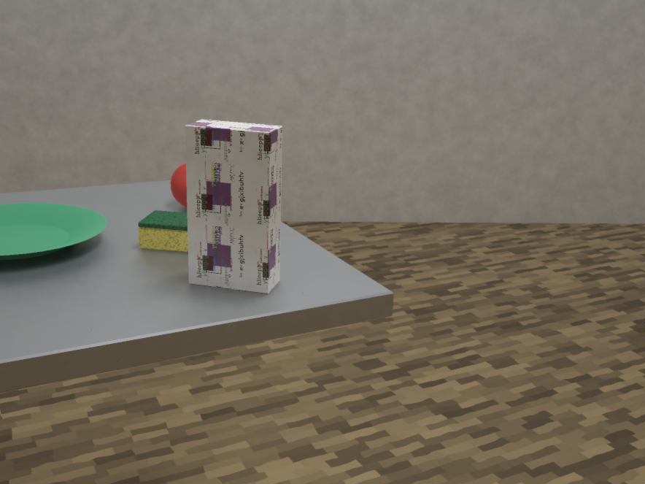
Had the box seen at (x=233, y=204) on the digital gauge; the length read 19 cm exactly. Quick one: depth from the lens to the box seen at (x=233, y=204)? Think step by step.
Actual size ≈ 19.0 cm (your figure)
Edge pixels: (231, 288), (234, 122)
Size in pixels = √((234 - 231)² + (288 - 122)²) = 166 px
Focal length ≈ 750 px
Distance from the camera = focal length × actual size / size in pixels = 750 × 19.0 / 166 = 85.8 cm
